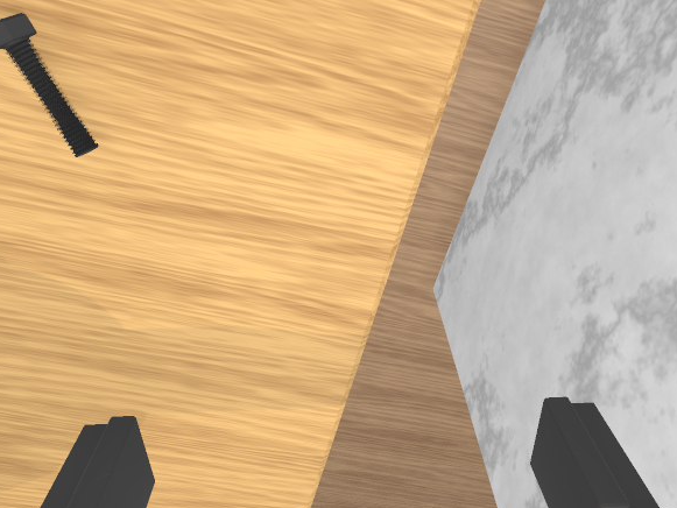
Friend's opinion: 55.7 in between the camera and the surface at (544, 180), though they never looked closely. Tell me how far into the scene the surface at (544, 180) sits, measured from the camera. That's 30.3 in.
